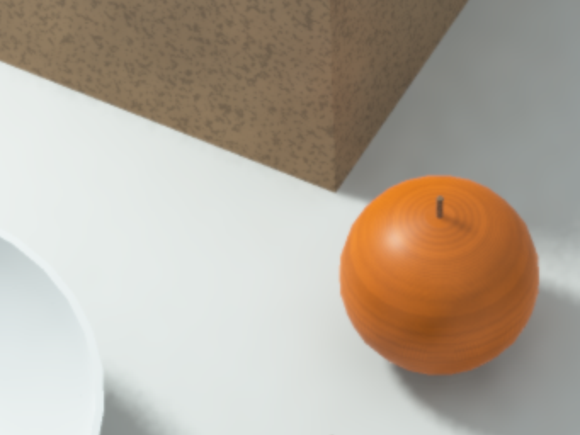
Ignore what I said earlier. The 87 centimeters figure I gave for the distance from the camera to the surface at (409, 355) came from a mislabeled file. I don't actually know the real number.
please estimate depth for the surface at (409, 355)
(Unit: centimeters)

103.8cm

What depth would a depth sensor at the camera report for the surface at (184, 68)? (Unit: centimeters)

112cm

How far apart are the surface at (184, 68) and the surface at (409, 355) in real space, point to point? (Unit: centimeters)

16.1cm

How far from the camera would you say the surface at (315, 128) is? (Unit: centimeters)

110.5cm

